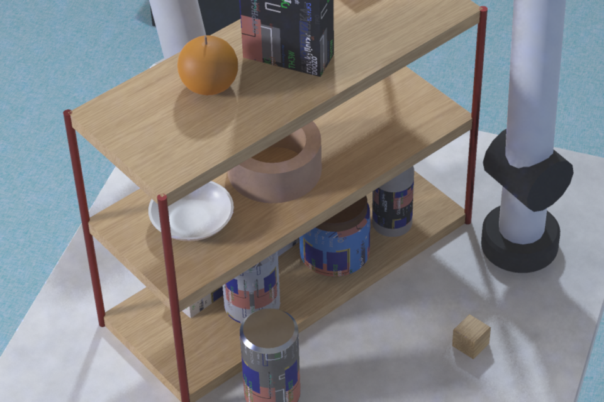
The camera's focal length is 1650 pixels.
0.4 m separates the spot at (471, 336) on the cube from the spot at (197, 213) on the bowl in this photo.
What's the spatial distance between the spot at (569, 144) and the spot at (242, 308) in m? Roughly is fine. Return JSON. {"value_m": 1.7}
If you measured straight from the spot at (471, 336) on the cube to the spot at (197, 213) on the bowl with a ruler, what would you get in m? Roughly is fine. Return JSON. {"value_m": 0.4}
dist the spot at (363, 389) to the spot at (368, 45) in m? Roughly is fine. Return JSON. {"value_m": 0.5}
